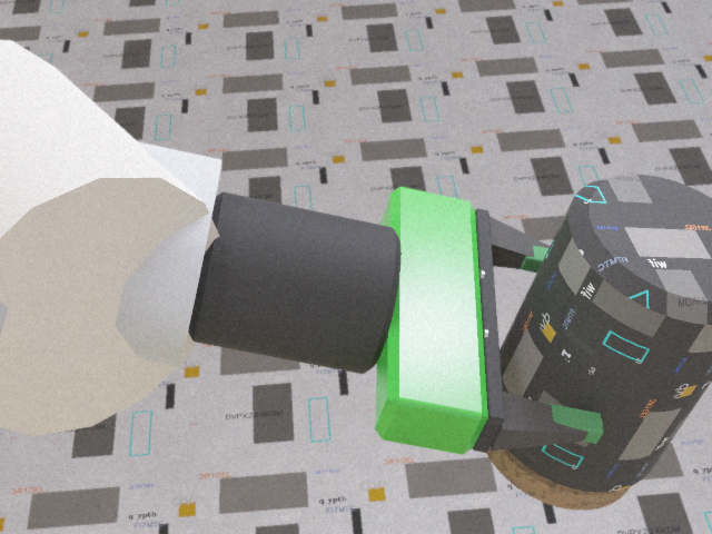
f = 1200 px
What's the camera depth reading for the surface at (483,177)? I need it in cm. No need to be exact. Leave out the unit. 219
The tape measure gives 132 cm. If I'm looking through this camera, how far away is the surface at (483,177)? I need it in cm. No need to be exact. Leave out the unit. 132
